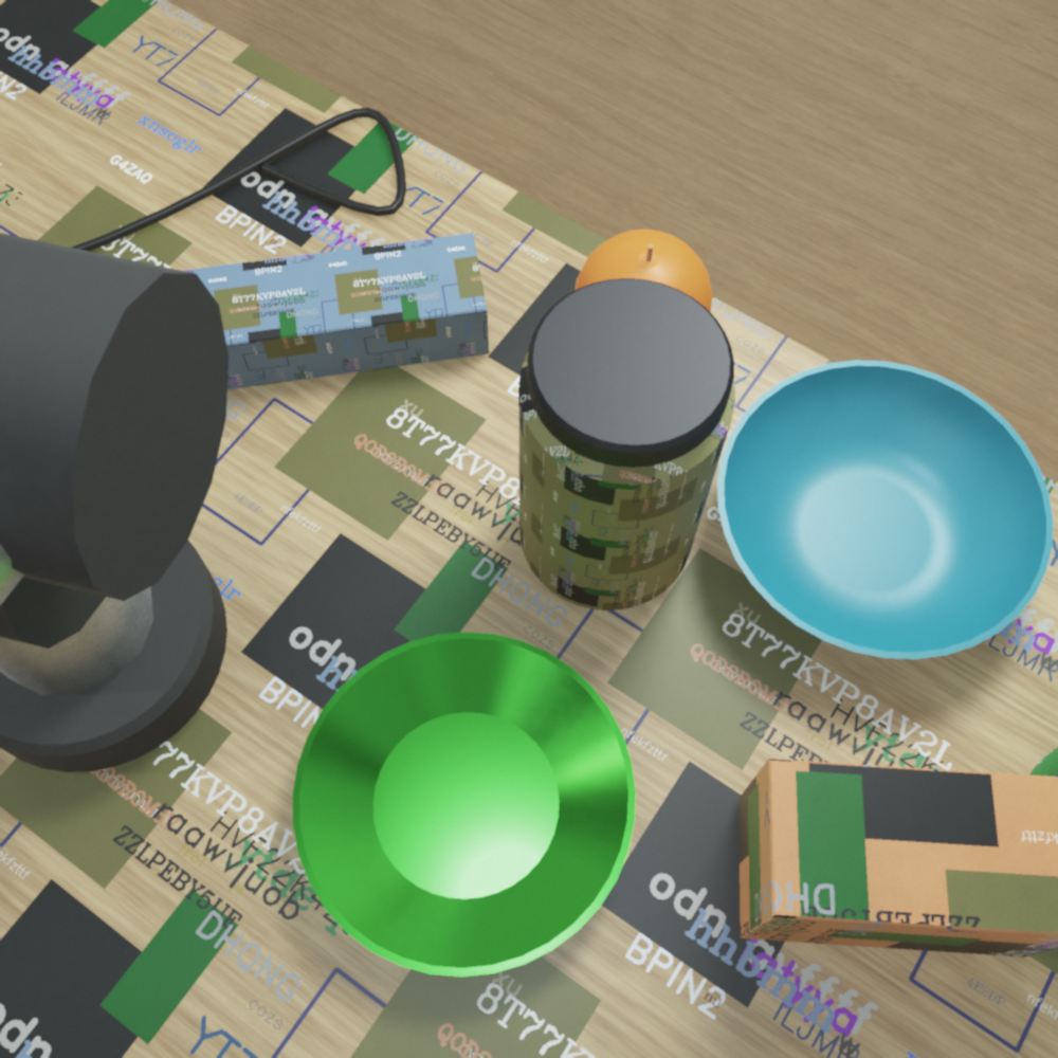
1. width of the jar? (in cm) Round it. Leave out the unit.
8
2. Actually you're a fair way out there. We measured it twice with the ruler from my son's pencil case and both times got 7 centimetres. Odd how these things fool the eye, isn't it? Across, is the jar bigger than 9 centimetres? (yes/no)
No
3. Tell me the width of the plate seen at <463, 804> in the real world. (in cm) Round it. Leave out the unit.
13
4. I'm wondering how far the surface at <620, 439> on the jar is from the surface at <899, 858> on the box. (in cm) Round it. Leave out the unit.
17
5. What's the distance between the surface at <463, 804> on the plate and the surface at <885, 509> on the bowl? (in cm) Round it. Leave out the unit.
22
